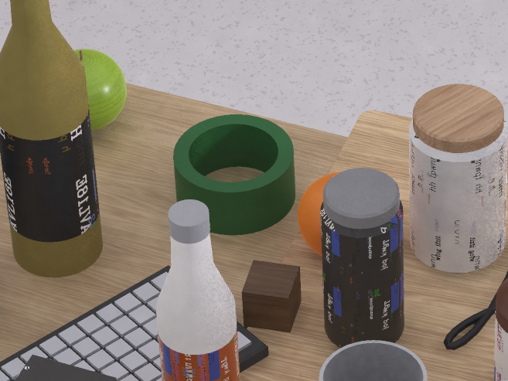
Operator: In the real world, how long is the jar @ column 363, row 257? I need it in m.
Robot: That's around 0.14 metres.
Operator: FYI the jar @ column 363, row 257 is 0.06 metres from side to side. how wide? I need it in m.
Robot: 0.06 metres wide.
